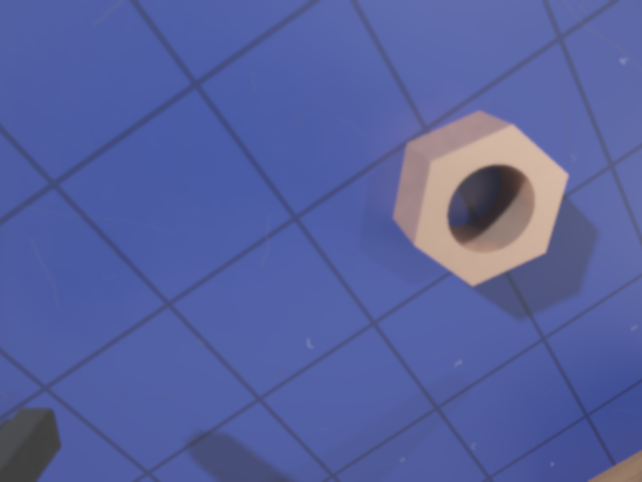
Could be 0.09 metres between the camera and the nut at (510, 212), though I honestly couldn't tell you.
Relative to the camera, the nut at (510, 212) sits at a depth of 0.11 metres.
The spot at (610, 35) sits 0.1 metres from the camera.
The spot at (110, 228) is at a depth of 0.1 metres.
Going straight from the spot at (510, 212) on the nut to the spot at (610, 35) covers 0.04 metres.
